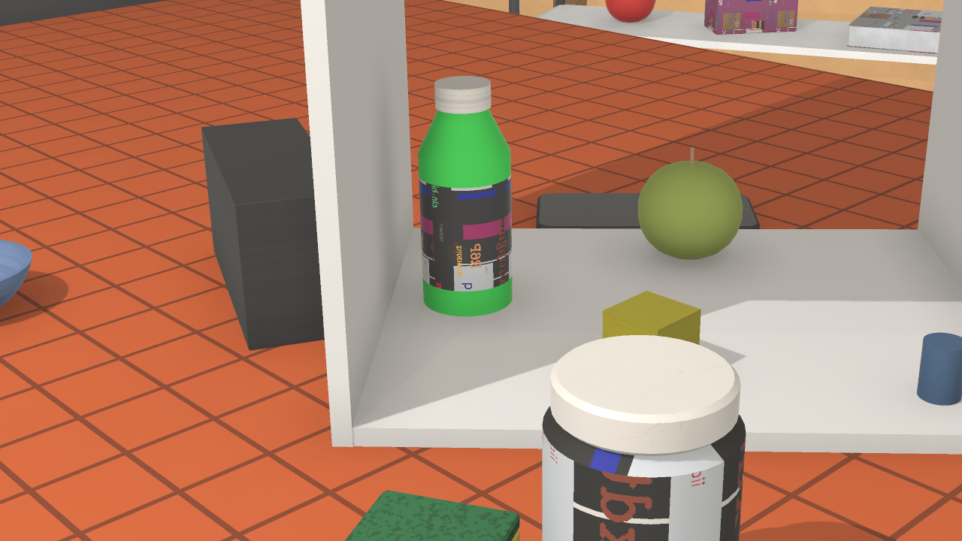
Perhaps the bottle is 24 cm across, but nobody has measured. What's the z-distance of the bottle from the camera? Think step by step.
Physical size: about 4.9 cm
Edge pixels: (419, 196), (510, 195)
Size in the image = sqrt((510 - 419)^2 + (196 - 195)^2) = 91 px
Focal length: about 1300 px
Depth = focal length * physical size / size in the image = 1300 * 4.9 / 91 = 70.0 cm
